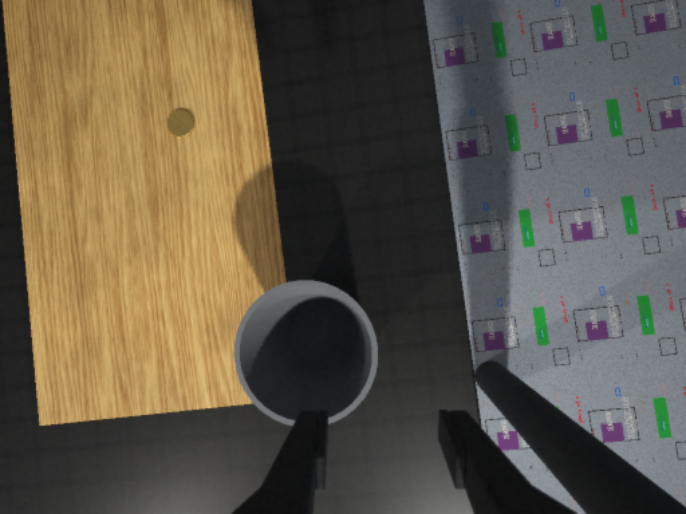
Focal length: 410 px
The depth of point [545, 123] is 1.18 meters.
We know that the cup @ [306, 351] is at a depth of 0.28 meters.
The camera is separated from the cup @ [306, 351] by 0.28 meters.
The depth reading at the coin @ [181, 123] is 0.3 meters.
